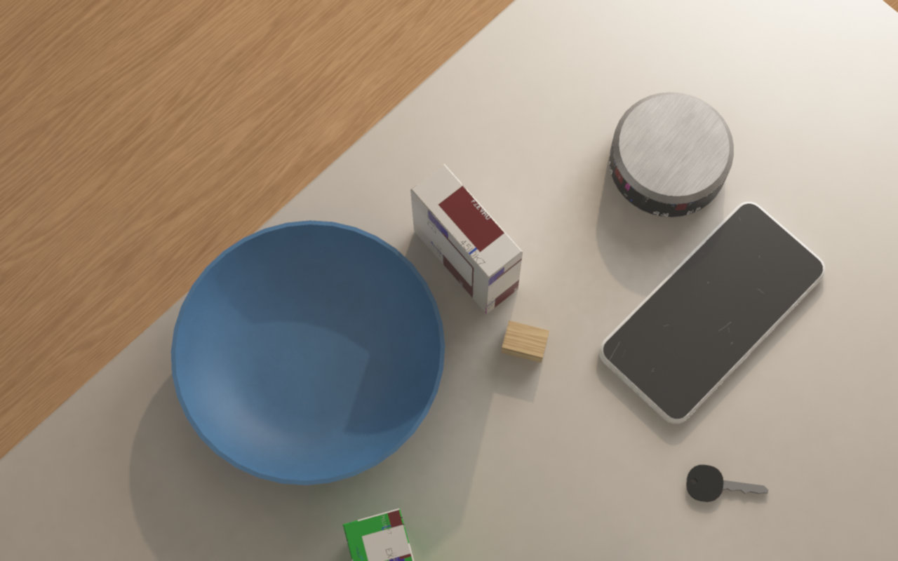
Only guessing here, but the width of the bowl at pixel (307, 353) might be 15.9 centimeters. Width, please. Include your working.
Distance ≈ 96.4 cm
Edge pixels: (211, 448), (403, 256)
Size in pixels = √((403 − 211)² + (448 − 256)²) = 272 px
Focal length ≈ 1440 px
Physical size = distance × size in pixels ÷ focal length = 96.4 × 272 ÷ 1440 = 18.2 cm
